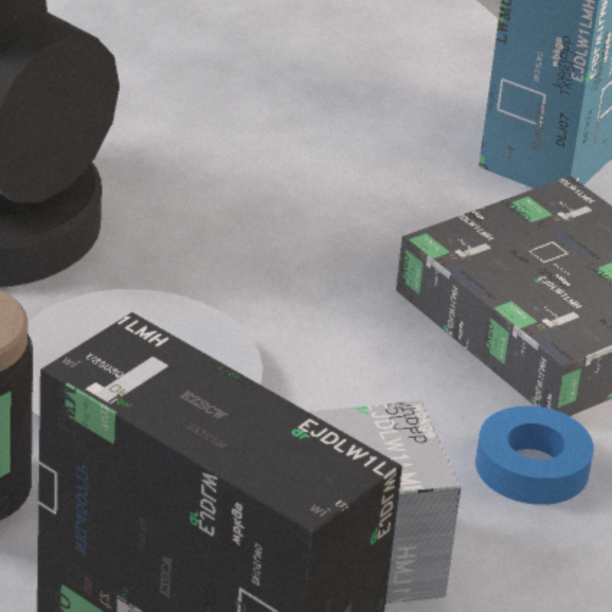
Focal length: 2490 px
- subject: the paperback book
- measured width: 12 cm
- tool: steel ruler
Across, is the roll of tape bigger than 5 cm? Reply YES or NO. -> YES
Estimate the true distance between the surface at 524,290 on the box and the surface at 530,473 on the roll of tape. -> They're about 14 cm apart.
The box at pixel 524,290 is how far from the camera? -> 147 cm or so.
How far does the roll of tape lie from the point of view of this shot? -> 137 cm, roughly.
